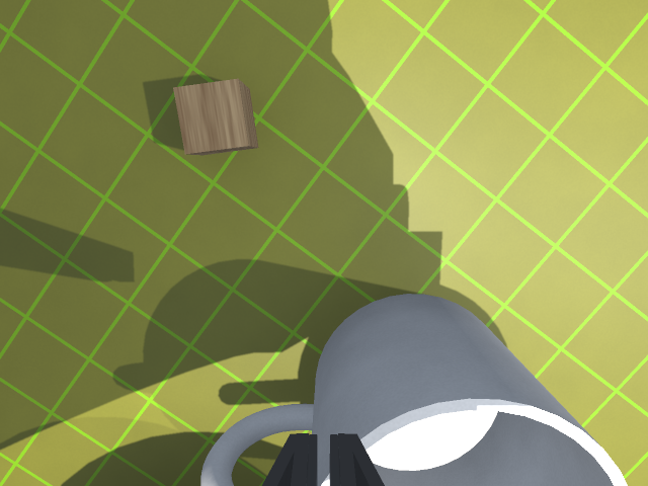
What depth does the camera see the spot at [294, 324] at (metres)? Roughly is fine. About 0.2 m.
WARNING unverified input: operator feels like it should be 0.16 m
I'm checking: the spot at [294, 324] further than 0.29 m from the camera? no
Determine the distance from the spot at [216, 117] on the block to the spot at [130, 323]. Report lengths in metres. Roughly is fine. Roughly 0.1 m in a straight line.
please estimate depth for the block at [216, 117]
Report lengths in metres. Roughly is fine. The camera is 0.16 m from the block at [216, 117].
